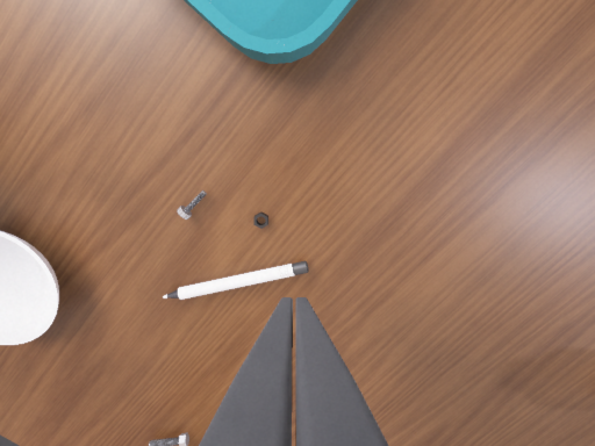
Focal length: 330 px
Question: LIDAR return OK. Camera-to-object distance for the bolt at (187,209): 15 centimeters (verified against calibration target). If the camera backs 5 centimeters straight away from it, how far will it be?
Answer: 20 centimeters

